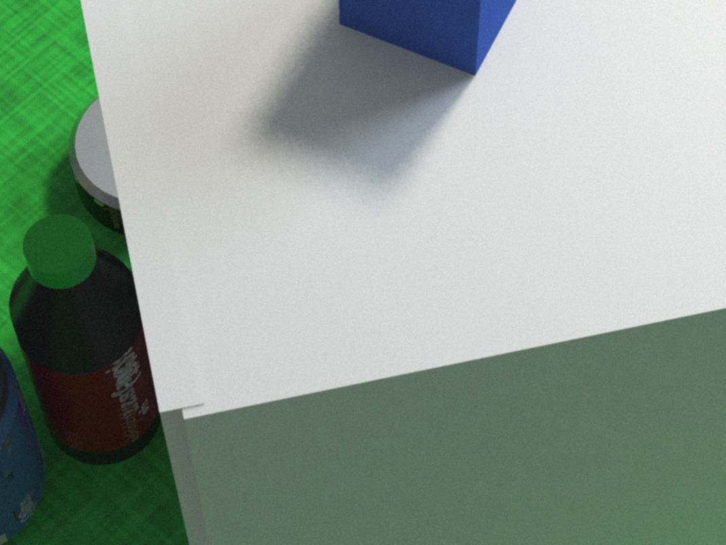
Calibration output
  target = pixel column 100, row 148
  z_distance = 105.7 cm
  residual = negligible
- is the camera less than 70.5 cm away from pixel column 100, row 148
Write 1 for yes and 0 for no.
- 0
